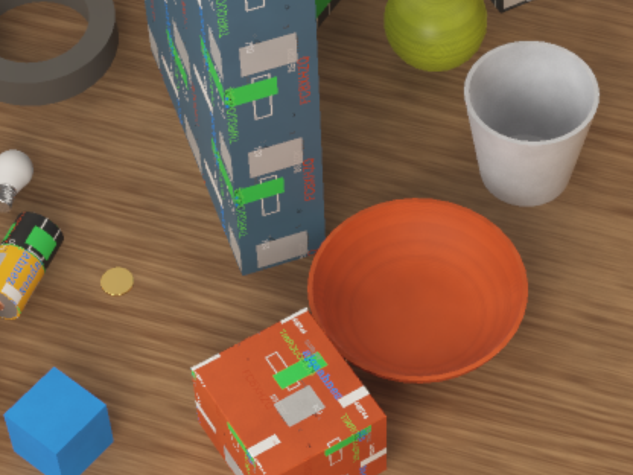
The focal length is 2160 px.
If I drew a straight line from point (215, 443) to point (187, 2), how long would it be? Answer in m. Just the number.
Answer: 0.26
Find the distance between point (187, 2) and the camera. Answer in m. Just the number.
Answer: 1.26
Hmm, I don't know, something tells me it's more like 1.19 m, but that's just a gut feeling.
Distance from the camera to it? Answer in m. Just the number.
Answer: 1.26
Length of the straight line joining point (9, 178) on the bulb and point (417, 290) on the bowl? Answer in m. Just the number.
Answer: 0.27
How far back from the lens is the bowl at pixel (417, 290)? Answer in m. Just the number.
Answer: 1.36
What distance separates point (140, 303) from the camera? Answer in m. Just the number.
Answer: 1.36
